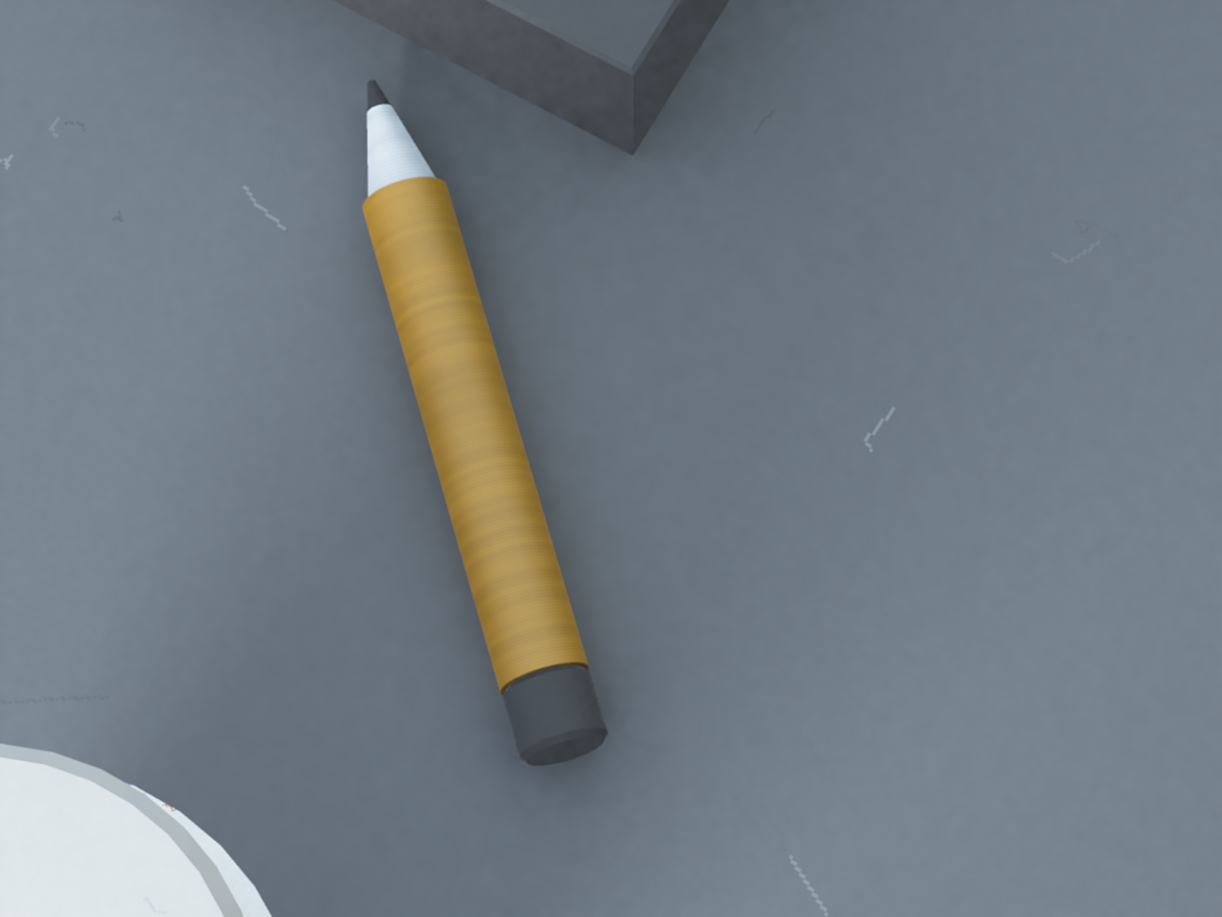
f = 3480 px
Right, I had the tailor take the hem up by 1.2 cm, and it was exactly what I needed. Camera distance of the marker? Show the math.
Real span ≈ 1.4 cm
Endpoints: (426, 433), (511, 408)
Apparent span = √((511 - 426)² + (433 - 408)²) = 89 px
Depth = focal length × real span / apparent span = 3480 × 1.4 / 89 = 54.7 cm
